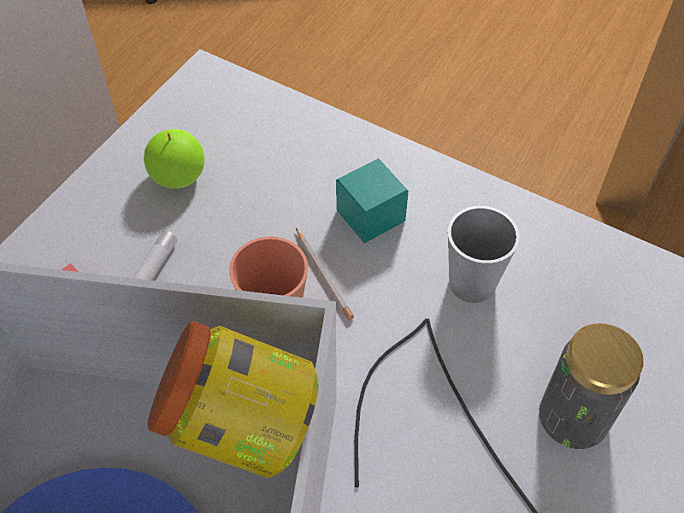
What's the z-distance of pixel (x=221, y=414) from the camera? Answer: 0.564 meters
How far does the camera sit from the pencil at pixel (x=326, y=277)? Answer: 0.867 meters
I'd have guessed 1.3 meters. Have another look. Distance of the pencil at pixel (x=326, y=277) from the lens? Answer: 0.867 meters
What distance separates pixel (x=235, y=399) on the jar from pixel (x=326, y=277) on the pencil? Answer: 0.315 meters
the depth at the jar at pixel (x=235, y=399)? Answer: 0.566 meters
